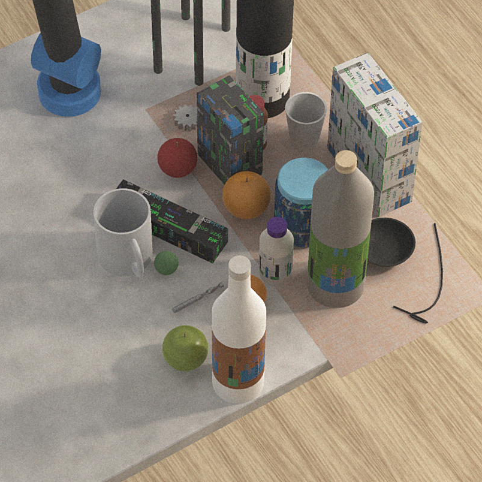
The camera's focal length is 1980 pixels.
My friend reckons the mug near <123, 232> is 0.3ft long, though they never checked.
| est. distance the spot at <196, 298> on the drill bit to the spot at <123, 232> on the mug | 0.6ft |
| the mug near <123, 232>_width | 0.3ft |
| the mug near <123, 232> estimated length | 0.4ft |
